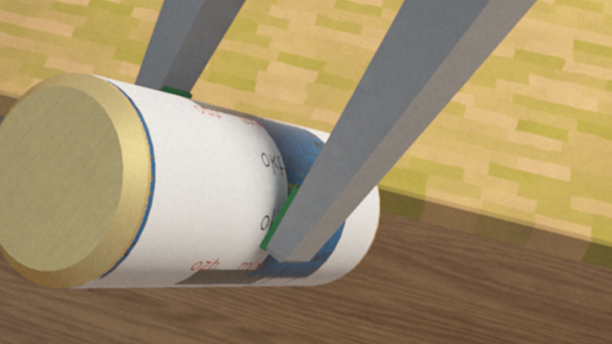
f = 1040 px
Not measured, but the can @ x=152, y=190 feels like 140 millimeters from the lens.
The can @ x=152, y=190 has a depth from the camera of 240 millimeters.
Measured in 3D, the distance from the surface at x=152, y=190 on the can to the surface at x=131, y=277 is 27 millimeters.
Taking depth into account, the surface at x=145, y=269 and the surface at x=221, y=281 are 44 millimeters apart.
